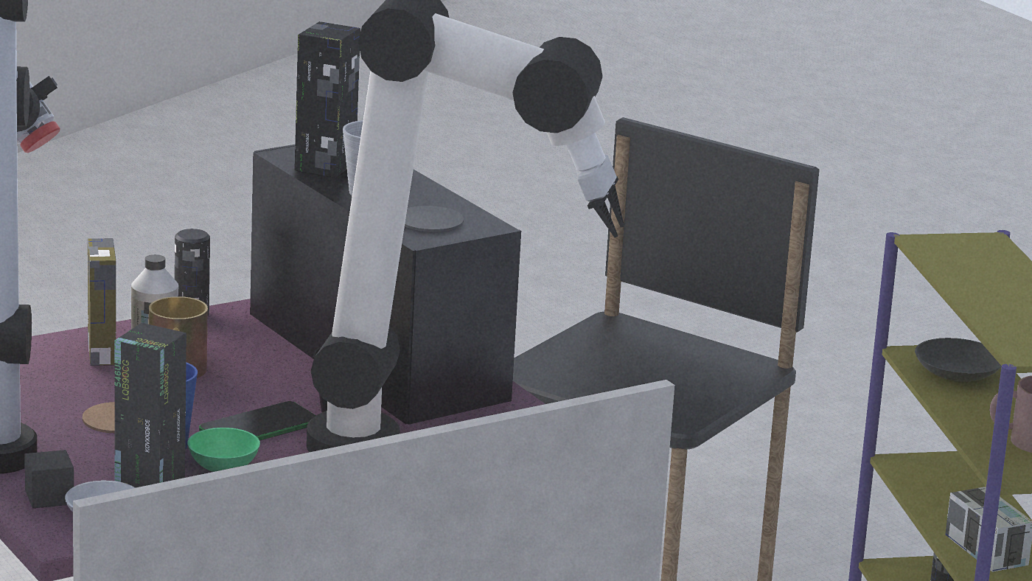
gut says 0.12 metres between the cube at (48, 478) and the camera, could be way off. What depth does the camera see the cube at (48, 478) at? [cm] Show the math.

Actual span ≈ 6.2 cm
Opposite edges: (25, 481), (73, 476)
Span in the image = √((73 − 25)² + (481 − 476)²) = 48 px
Focal length ≈ 2840 px
Depth = focal length × actual span / span in the image = 2840 × 6.2 / 48 = 366.8 cm
